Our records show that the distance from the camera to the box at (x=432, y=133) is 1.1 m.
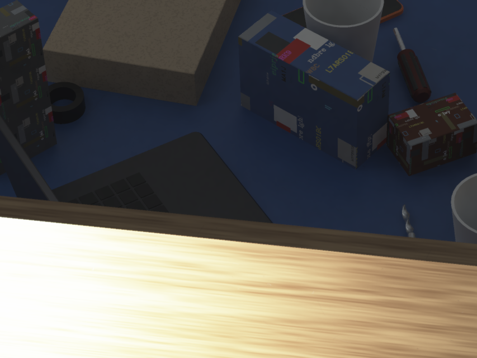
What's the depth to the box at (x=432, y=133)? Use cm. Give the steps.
Depth ≈ 110.0 cm (as stated)
No estimate is needed, so the answer is 110.0 cm.
